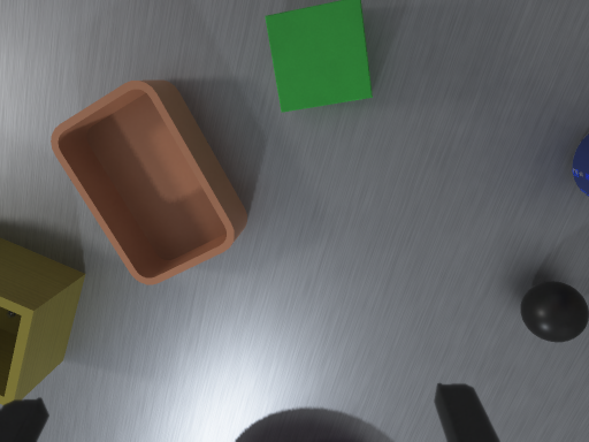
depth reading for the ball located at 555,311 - 298 millimetres.
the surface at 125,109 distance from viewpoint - 335 millimetres.
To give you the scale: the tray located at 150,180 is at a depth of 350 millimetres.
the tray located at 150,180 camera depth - 350 millimetres.
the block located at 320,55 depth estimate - 261 millimetres.
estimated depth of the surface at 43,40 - 334 millimetres.
